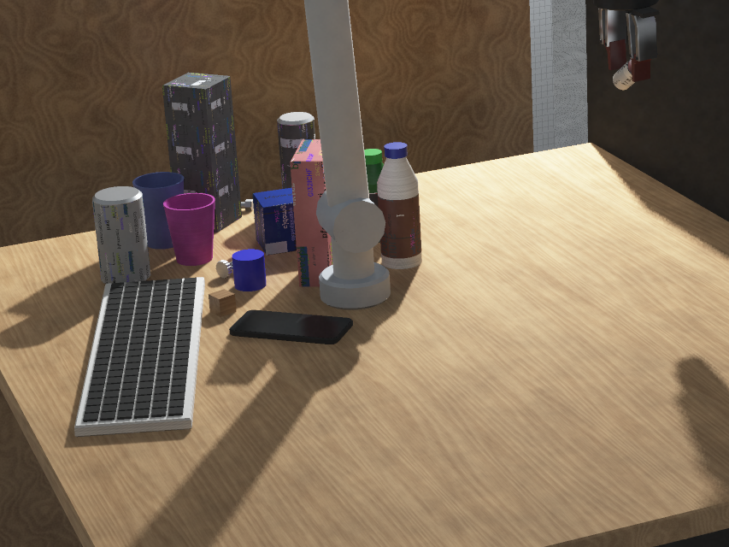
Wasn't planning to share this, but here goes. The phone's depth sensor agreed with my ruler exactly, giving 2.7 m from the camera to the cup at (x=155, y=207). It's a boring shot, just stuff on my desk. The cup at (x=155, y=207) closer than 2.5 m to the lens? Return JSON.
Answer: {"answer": false}
